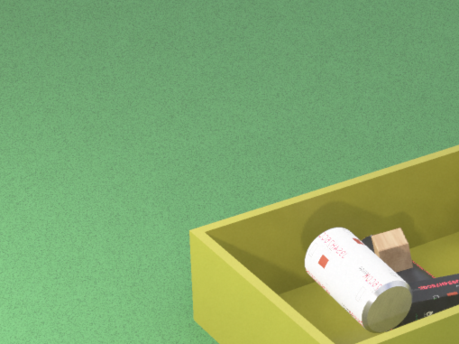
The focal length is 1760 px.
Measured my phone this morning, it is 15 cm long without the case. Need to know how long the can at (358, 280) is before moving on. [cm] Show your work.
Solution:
Distance from the camera ~ 191.1 cm
Endpoints: (316, 238), (401, 321)
Size in the image = sqrt((401 - 316)**2 + (321 - 238)**2) = 119 px
True size = distance from the camera * size in the image / focal length = 191.1 * 119 / 1760 = 12.9 cm
